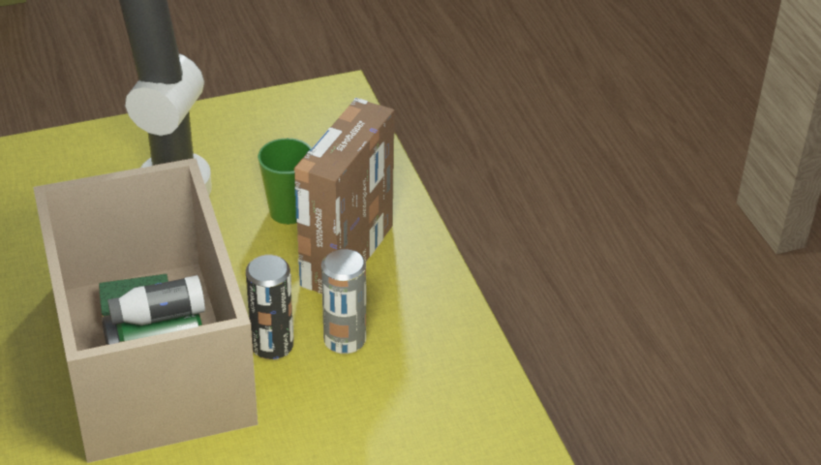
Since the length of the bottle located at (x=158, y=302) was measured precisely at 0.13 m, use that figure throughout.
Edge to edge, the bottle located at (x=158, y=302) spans 0.05 m.
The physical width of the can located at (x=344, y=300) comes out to 0.06 m.
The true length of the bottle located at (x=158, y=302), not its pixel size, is 0.13 m.
